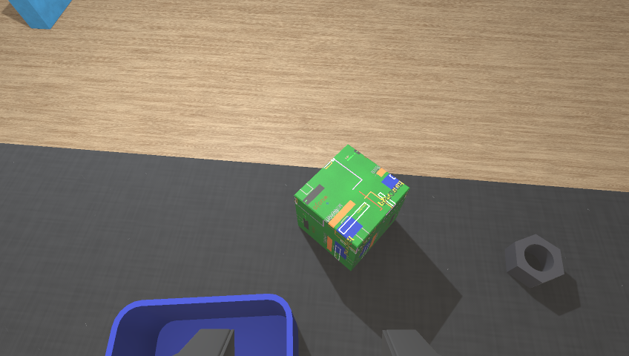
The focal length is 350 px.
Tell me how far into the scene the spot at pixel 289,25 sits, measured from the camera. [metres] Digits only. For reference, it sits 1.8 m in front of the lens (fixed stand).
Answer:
1.8
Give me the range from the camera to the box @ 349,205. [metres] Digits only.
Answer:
0.289
